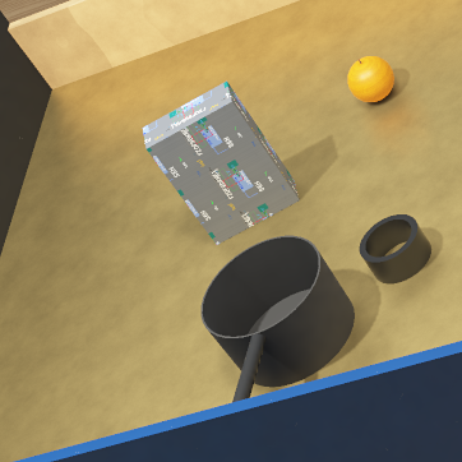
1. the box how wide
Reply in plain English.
My estimate is 0.16 meters.
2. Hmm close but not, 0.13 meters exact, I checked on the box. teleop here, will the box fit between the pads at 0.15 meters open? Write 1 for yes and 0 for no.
1
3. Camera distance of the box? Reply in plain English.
The depth is 2.58 meters.
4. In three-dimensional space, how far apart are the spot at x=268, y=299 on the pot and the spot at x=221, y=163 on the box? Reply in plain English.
It comes to 0.2 meters.
